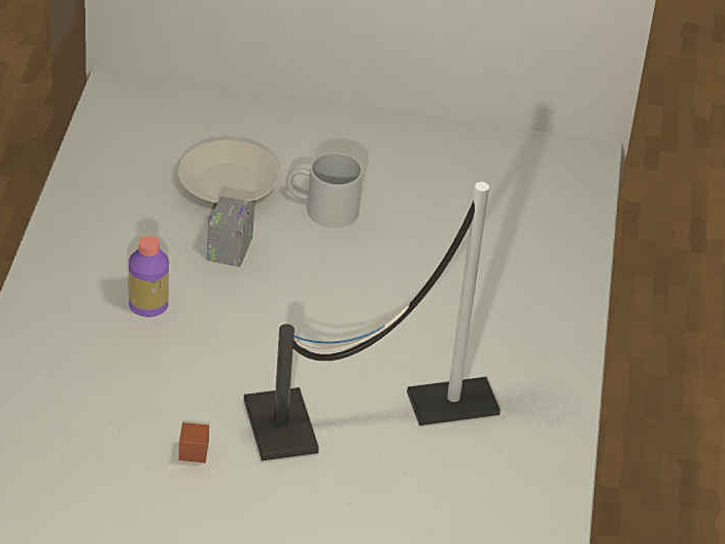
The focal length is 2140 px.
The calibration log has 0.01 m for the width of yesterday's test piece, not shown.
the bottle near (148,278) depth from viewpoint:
3.09 m
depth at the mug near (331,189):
3.26 m
